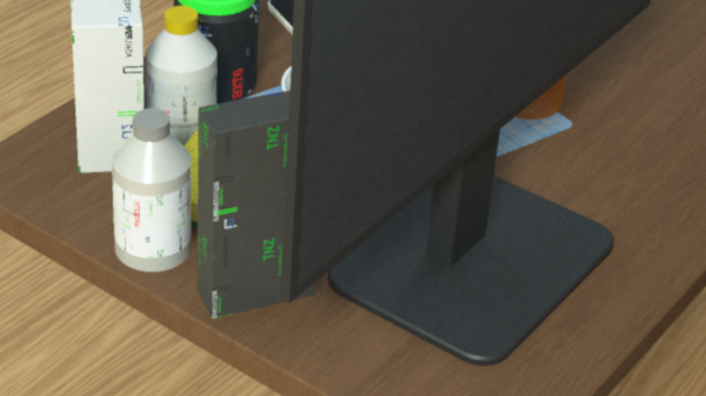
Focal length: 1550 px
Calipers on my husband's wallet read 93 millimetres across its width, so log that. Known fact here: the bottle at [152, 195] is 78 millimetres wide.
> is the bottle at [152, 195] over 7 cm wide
yes
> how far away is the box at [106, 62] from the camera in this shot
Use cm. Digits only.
167.5
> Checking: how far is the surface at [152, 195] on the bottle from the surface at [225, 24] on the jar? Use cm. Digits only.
31.7
